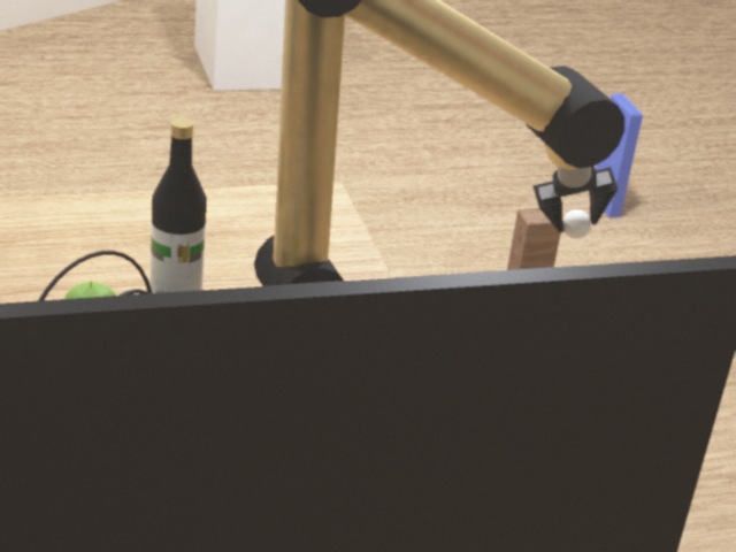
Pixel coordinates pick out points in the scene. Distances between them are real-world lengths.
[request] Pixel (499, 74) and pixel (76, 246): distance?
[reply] 0.756 m
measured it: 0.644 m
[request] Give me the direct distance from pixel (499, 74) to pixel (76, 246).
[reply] 0.644 m
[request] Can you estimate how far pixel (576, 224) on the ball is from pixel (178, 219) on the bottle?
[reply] 0.495 m
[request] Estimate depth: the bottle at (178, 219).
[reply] 1.643 m
